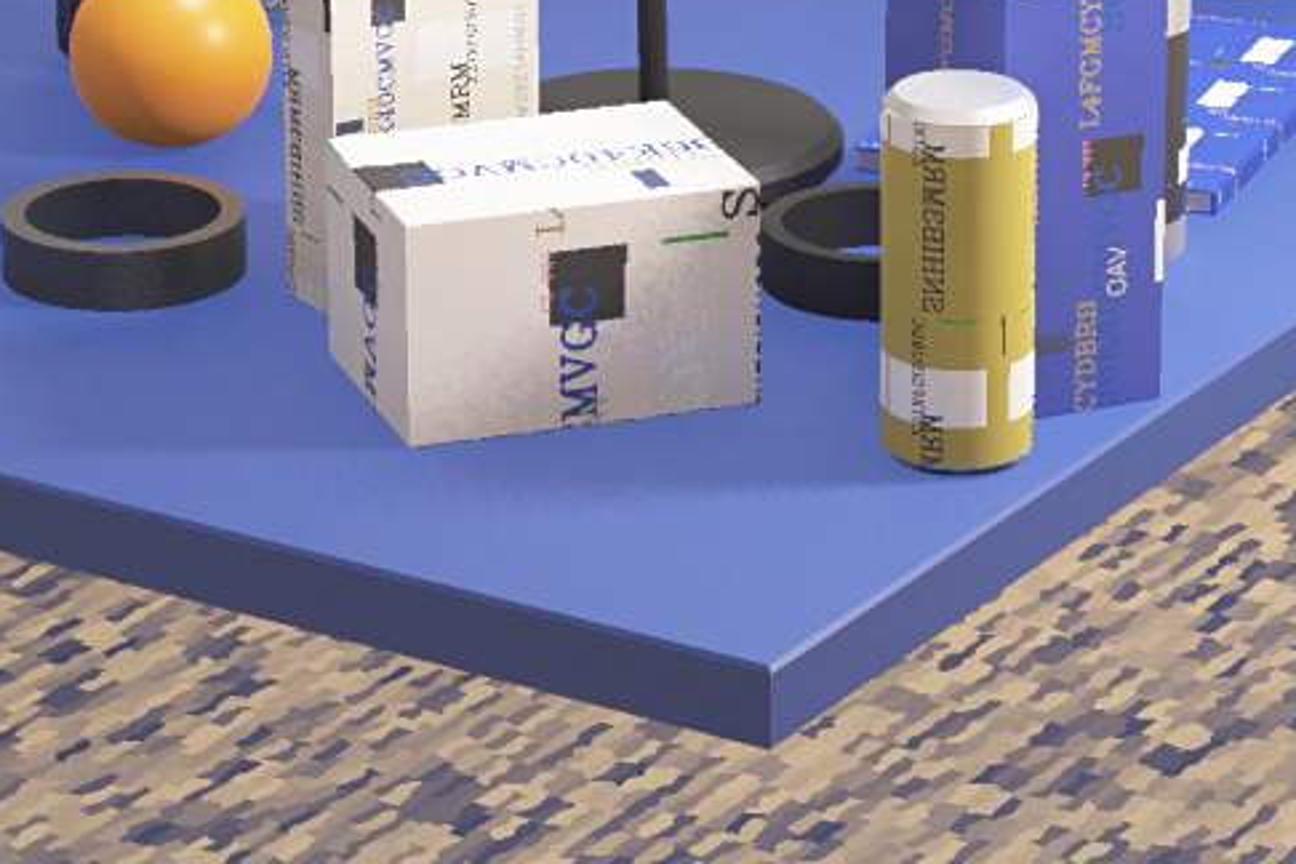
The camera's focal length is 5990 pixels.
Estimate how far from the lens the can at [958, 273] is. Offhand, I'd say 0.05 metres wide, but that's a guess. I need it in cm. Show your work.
Real span ≈ 5.2 cm
Endpoints: (880, 272), (1032, 274)
Span in the image = √((1032 − 880)² + (274 − 272)²) = 152 px
Distance from the camera = focal length × real span ÷ span in the image = 5990 × 5.2 ÷ 152 = 204.9 cm
